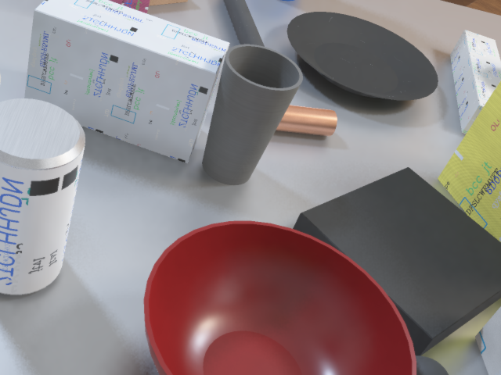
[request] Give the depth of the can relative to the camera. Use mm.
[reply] ~404 mm
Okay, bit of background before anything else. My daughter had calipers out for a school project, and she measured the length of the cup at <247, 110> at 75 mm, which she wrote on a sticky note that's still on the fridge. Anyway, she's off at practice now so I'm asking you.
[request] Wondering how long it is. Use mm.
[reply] 75 mm
